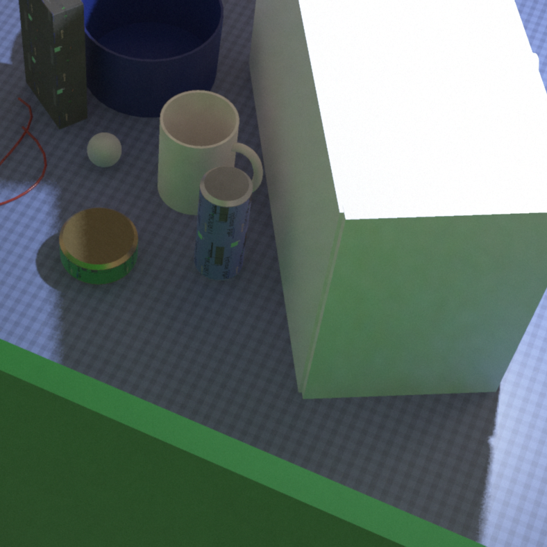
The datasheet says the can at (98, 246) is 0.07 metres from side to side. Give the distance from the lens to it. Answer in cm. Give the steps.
True span = 7.0 cm (given)
Opposite edges: (60, 246), (137, 246)
Span in the image = 137 - 60 = 77 px
Focal length ≈ 1220 px
Depth = focal length × true span / span in the image = 1220 × 7.0 / 77 = 110.9 cm
